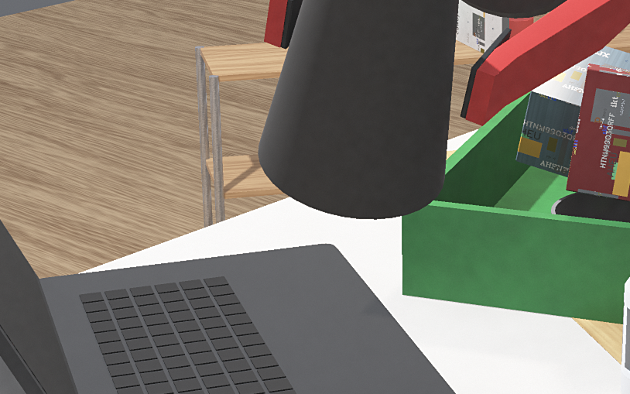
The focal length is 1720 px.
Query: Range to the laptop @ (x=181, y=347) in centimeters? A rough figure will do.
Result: Roughly 119 cm.
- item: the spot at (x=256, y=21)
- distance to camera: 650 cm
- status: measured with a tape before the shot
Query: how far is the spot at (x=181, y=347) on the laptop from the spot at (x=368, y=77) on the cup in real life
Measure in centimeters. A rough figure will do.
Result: 69 cm
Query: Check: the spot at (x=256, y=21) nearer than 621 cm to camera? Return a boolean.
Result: False
